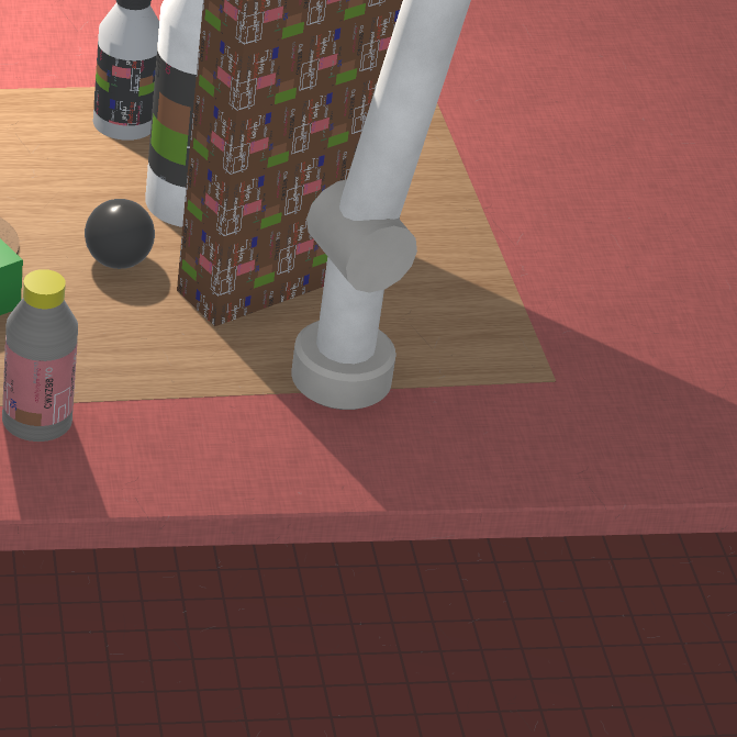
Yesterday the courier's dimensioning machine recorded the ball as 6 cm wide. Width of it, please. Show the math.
True span = 6.0 cm (given)
Answer: 6.0 cm
